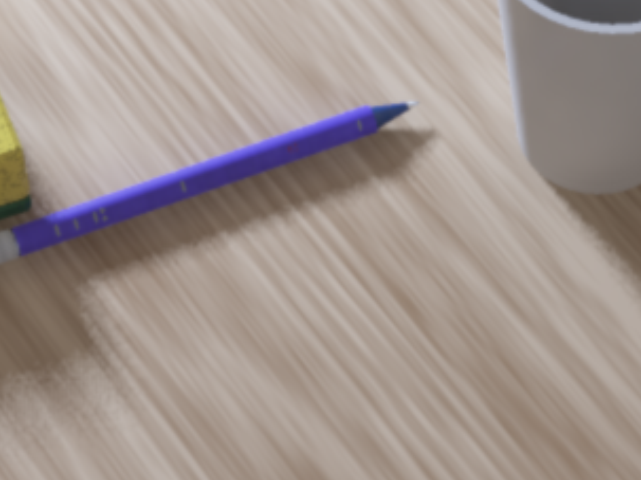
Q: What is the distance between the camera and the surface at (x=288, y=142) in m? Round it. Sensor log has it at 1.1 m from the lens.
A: 1.1 m
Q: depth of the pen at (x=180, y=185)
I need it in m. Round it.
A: 1.09 m
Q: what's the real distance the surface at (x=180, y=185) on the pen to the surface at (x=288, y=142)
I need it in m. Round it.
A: 0.04 m
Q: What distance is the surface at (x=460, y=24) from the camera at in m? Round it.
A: 1.14 m
